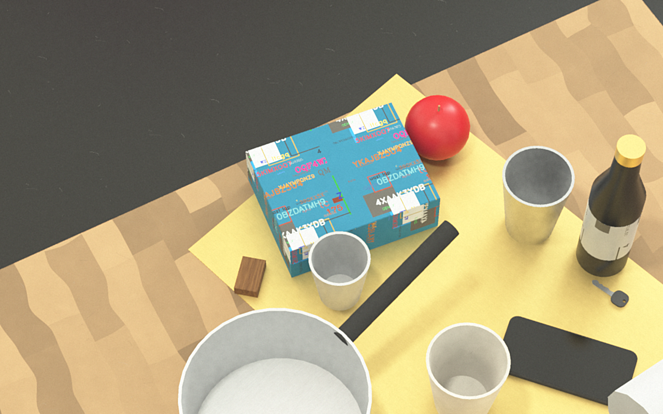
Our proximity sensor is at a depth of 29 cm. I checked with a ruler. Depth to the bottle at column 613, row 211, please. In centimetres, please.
about 174 cm
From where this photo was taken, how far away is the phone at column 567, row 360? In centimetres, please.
about 180 cm
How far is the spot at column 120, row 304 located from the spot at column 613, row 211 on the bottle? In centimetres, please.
about 57 cm
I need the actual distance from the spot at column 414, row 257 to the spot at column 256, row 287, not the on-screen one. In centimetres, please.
about 21 cm
